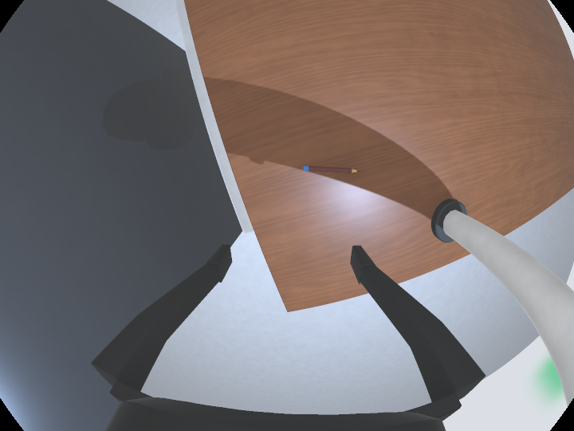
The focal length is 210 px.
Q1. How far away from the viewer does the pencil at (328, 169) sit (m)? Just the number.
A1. 0.339

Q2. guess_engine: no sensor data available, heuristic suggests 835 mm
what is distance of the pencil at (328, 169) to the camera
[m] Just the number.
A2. 0.339

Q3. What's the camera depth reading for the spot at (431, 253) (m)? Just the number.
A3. 0.377

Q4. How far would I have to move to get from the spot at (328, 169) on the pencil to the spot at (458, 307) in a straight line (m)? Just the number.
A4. 1.997

